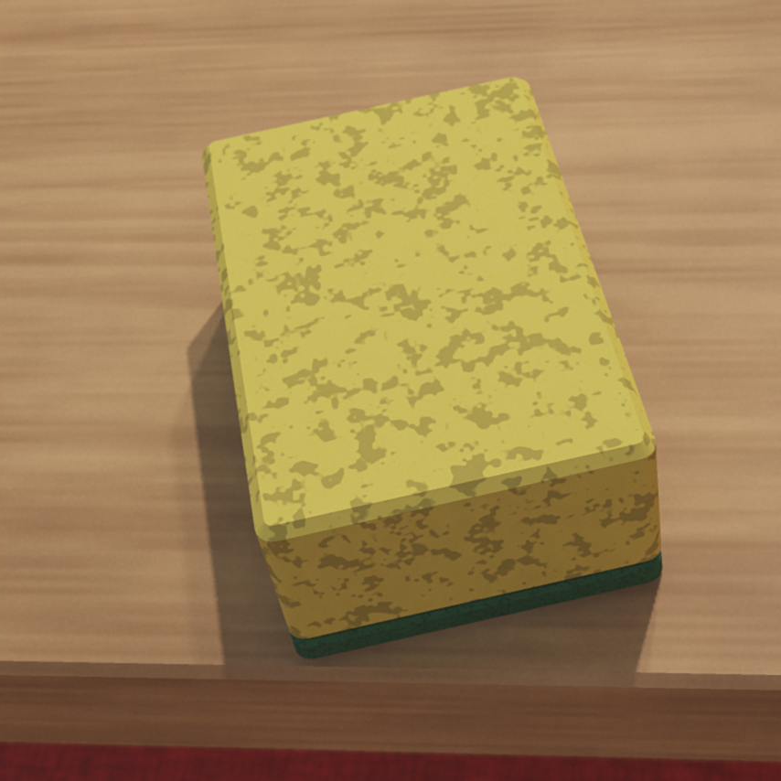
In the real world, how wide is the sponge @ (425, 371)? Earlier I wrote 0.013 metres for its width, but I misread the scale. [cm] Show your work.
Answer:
Depth ≈ 32.7 cm
Edge pixels: (238, 406), (611, 320)
Size in the image = sqrt((611 - 238)^2 + (406 - 320)^2) = 383 px
Focal length ≈ 1760 px
True size = depth * size in the image / focal length = 32.7 * 383 / 1760 = 7.1 cm
